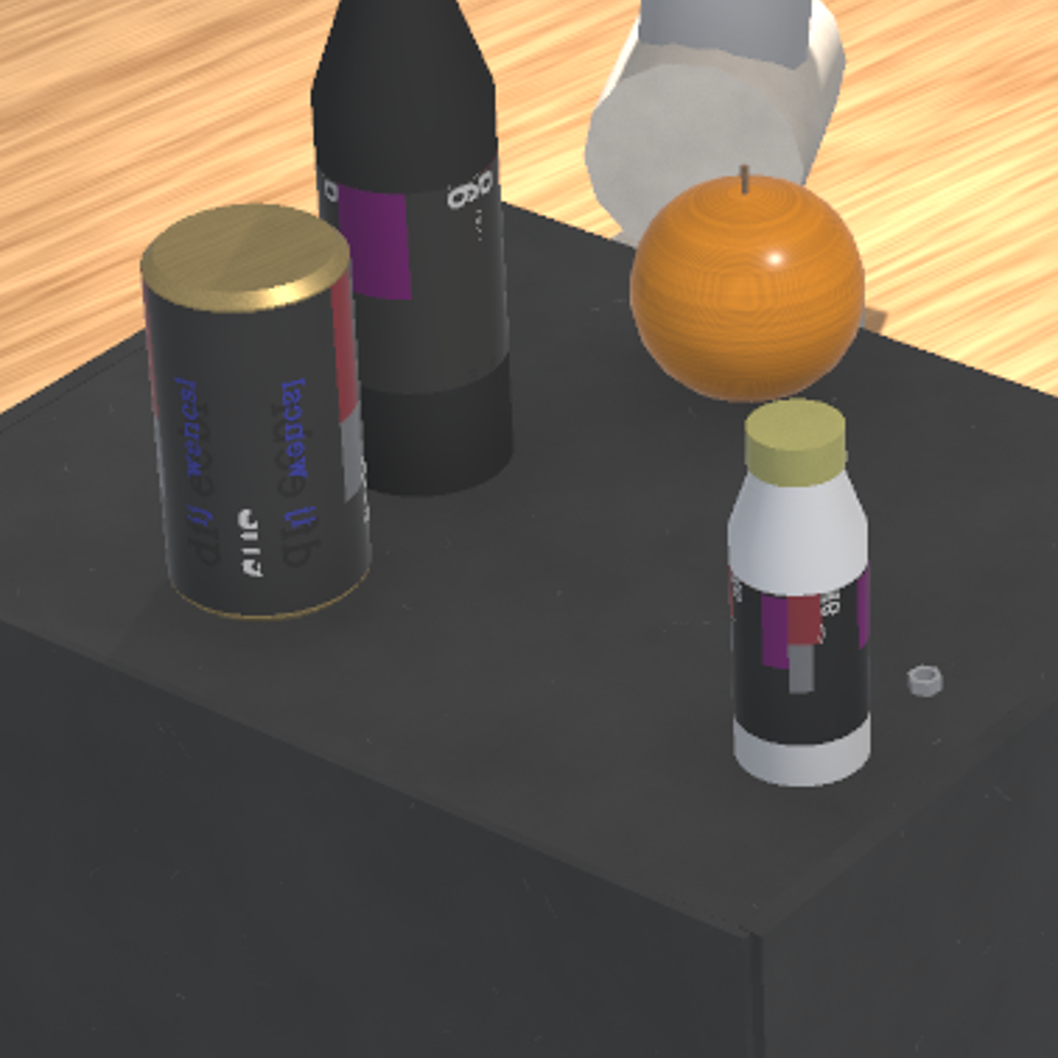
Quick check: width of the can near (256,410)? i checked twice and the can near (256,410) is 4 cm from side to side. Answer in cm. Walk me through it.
Real size = 4.0 cm (from the question)
There's nothing to calculate: the width is 4.0 cm.
